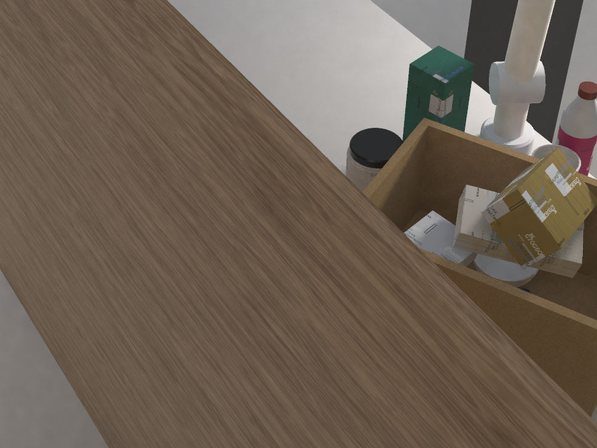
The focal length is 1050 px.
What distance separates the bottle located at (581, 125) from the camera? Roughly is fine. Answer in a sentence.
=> The camera sees the bottle located at (581, 125) at a depth of 158 centimetres.
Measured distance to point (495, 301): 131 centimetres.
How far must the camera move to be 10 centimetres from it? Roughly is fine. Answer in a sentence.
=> It works out to 121 centimetres.
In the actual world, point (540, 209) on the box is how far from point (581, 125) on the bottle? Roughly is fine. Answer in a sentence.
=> The 3D distance between point (540, 209) on the box and point (581, 125) on the bottle comes to 31 centimetres.
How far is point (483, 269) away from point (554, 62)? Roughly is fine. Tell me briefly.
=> Straight-line distance, point (483, 269) to point (554, 62): 163 centimetres.
